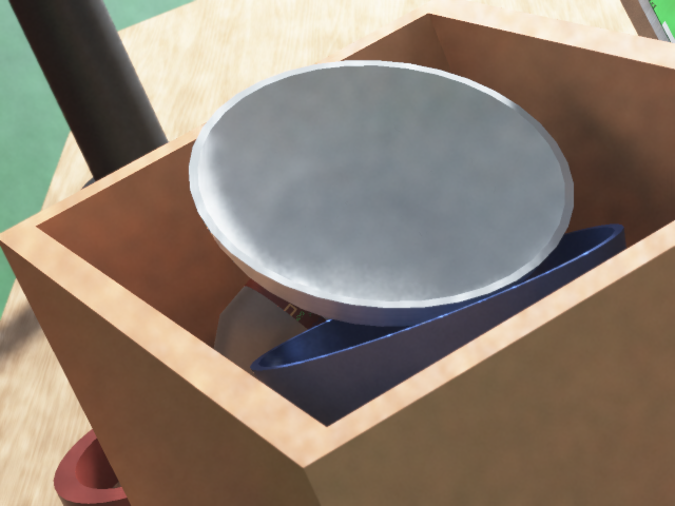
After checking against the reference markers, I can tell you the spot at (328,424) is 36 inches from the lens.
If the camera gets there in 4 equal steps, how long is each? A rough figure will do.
9 inches
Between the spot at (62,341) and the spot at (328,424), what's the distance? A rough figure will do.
8 inches
